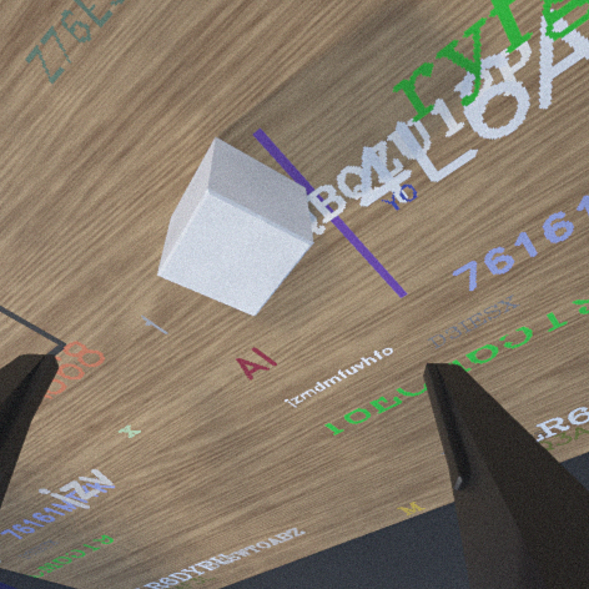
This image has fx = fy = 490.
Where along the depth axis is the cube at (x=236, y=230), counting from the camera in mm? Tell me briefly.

Around 125 millimeters.

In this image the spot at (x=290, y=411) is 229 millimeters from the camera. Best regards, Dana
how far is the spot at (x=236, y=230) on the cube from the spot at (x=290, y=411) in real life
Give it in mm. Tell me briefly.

Straight line: 127 millimeters.

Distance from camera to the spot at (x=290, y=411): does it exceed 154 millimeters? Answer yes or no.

yes

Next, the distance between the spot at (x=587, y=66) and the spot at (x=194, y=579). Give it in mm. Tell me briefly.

I get 391 millimeters.

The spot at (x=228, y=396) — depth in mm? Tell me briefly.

That's 219 millimeters.

